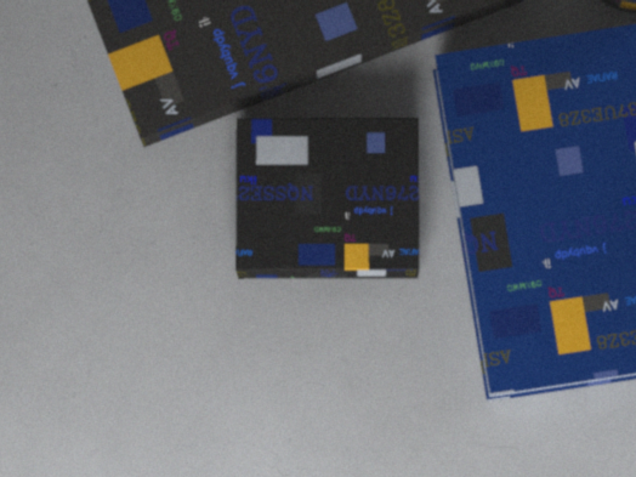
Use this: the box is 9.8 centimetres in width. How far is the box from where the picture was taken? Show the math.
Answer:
Physical size ≈ 9.8 cm, as given
Edge pixels: (236, 198), (418, 198)
Size in pixels = 418 - 236 = 182 px
Focal length ≈ 2400 px
Distance = focal length × physical size / size in pixels = 2400 × 9.8 / 182 = 129.2 cm
